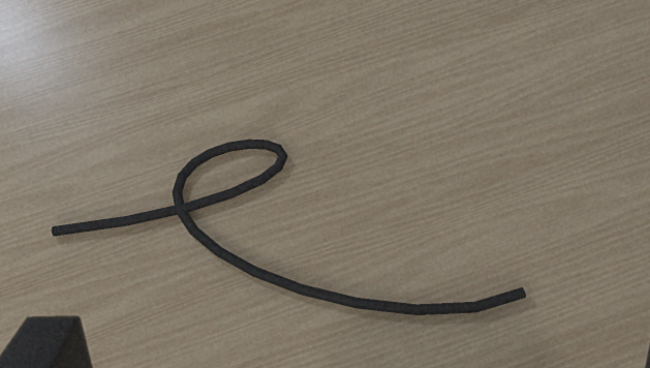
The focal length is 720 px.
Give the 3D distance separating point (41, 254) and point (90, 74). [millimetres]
89 millimeters
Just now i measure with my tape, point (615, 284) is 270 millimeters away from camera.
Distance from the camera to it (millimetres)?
270 millimeters
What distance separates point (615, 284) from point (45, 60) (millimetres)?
270 millimeters
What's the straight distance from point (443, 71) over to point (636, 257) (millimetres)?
112 millimeters
